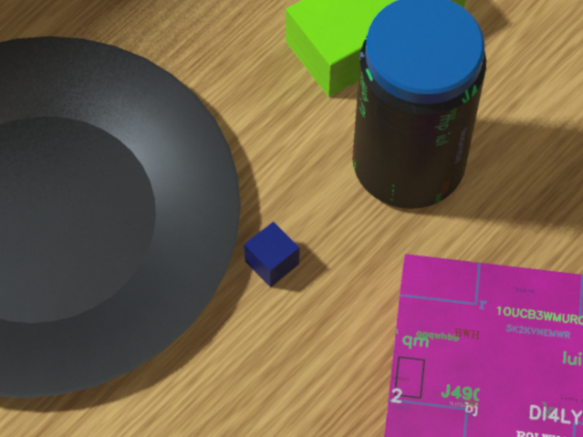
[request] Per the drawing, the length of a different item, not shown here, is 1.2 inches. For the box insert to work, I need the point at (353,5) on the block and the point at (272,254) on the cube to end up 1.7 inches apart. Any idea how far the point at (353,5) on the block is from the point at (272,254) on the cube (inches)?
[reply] 7.5 inches
